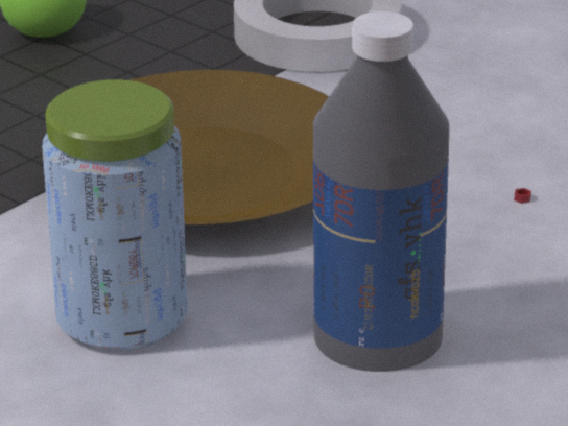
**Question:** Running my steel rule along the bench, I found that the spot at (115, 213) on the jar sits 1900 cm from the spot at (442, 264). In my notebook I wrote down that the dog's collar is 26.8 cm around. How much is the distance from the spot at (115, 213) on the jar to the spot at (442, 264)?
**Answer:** 1900 cm can't be right. It looks like about 17.3 cm.

